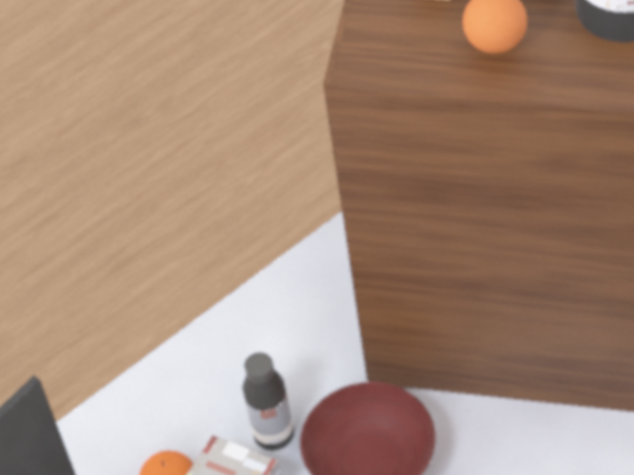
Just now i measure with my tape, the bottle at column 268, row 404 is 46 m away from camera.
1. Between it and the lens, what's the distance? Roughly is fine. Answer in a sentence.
It looks closer to 2.1 m, so I'd double-check that 46 m.
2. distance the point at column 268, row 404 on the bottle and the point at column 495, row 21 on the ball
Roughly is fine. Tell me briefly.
roughly 0.5 m
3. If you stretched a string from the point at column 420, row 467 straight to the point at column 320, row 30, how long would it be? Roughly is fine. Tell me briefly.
Approximately 1.8 m.
